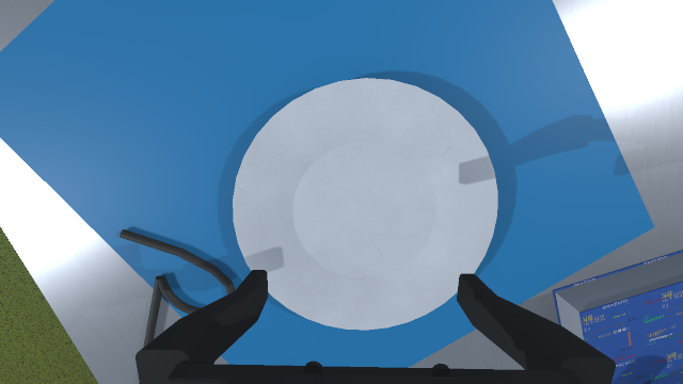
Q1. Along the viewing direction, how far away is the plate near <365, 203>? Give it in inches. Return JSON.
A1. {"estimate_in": 9.1}

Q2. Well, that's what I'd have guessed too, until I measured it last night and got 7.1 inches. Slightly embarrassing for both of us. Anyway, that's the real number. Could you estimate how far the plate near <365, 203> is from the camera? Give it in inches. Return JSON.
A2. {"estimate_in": 7.1}

